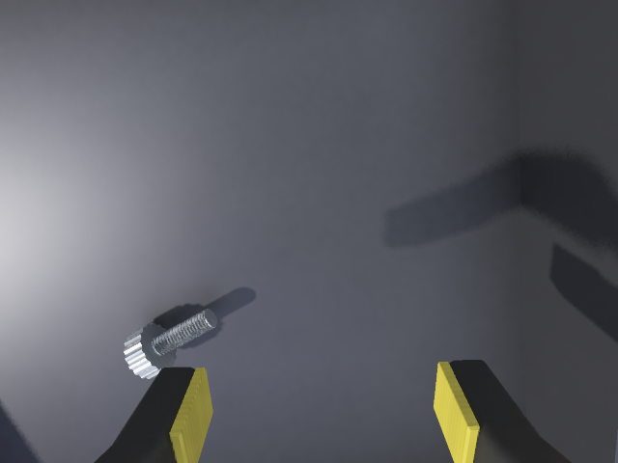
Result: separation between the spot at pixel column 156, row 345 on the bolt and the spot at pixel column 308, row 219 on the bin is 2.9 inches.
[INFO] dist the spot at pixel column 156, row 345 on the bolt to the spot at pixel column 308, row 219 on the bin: 2.9 inches
